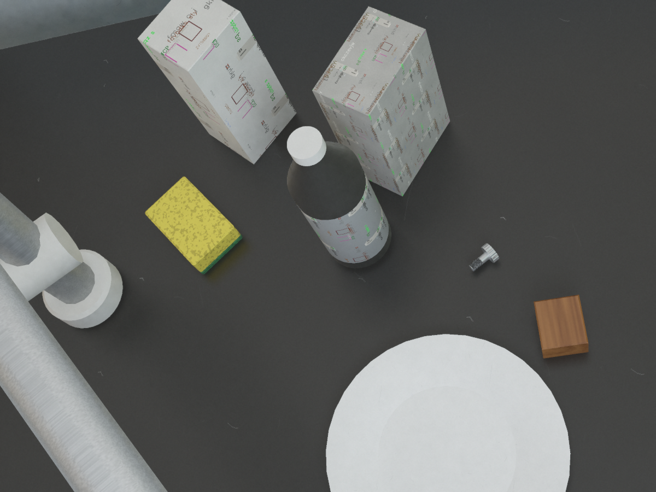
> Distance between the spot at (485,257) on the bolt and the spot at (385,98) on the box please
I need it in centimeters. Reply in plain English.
I get 19 cm.
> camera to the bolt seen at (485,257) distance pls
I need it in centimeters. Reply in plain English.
Approximately 91 cm.
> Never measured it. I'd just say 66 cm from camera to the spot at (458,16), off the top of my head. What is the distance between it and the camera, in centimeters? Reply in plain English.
Looks like 103 cm.
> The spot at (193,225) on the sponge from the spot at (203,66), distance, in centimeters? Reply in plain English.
Straight line: 18 cm.
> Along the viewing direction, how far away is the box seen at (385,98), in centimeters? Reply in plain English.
Close to 83 cm.
